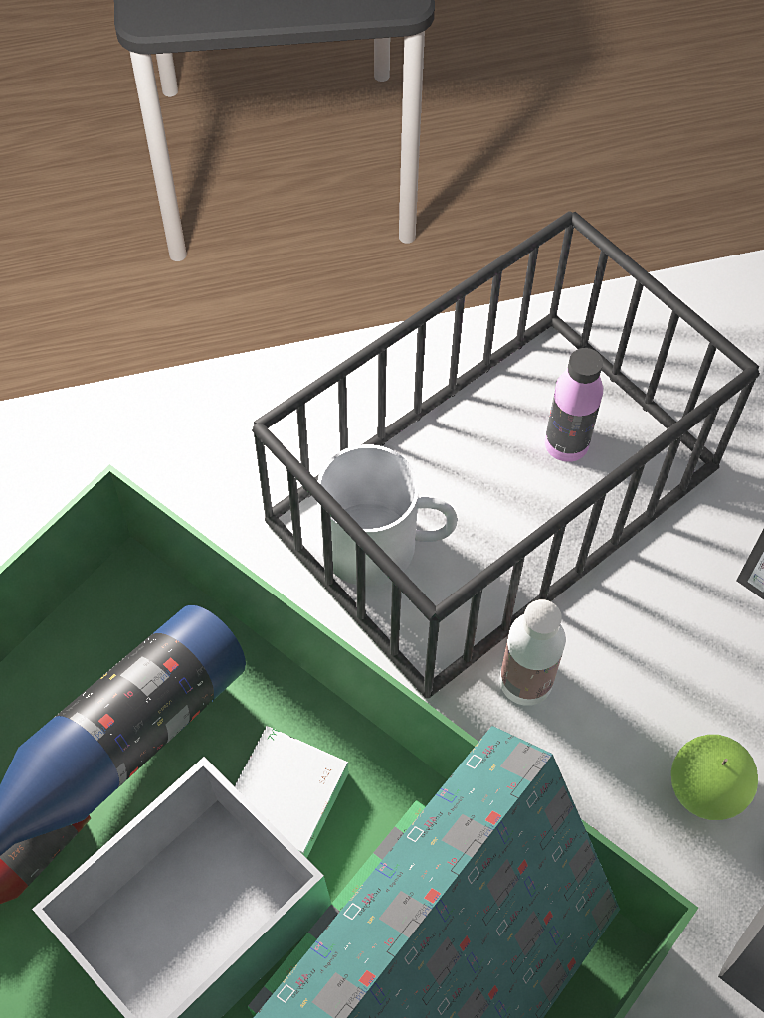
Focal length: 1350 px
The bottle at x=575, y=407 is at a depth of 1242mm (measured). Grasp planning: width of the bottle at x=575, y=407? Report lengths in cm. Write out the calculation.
Depth = 124.2 cm (given)
Edge pixels: (553, 399), (597, 410)
Span in pixels = √((597 − 553)² + (410 − 399)²) = 45 px
Physical span = depth × span in pixels / focal length = 124.2 × 45 / 1350 = 4.1 cm
